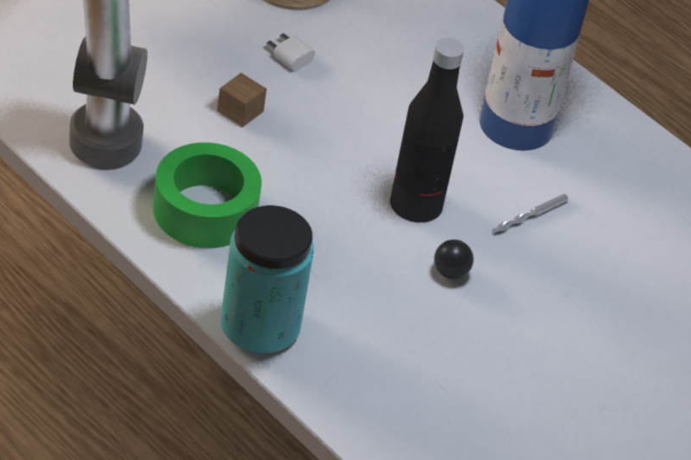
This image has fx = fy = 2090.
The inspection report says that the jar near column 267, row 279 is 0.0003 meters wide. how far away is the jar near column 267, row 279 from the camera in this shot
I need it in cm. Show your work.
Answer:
0.0003 meters can't be right, so I'll go by the picture.
Actual size ≈ 8.2 cm
Edges: (226, 272), (307, 286)
Size in the image = sqrt((307 - 226)^2 + (286 - 272)^2) = 82 px
Distance from the camera = focal length * actual size / size in the image = 2090 * 8.2 / 82 = 209.0 cm
